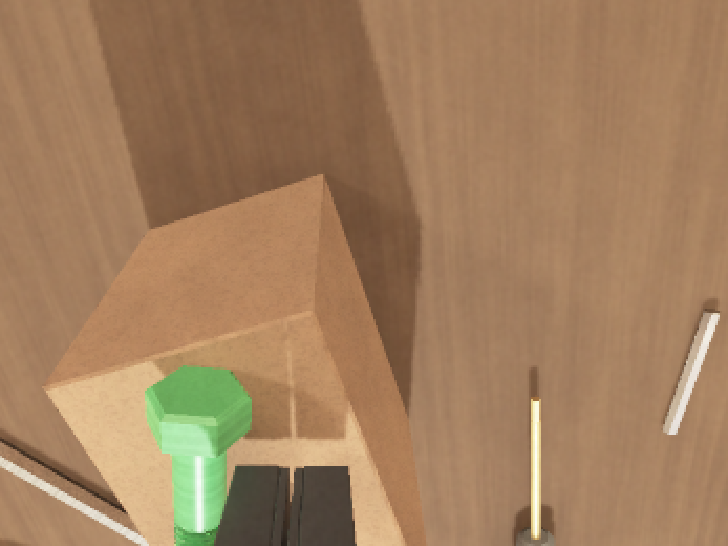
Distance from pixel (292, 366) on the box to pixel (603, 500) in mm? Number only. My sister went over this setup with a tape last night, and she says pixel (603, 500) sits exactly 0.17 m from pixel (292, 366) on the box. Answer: 170
